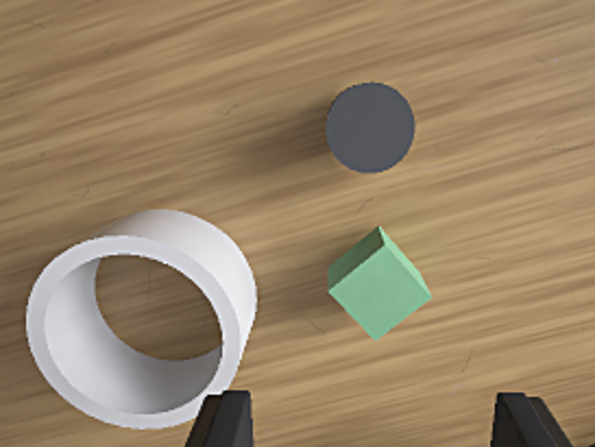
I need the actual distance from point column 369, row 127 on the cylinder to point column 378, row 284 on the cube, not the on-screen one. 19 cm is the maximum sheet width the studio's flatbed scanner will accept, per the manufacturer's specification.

Roughly 6.9 cm.

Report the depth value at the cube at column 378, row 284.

I'd say 22.3 cm.

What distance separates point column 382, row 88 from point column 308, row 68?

The distance is about 5.1 cm.

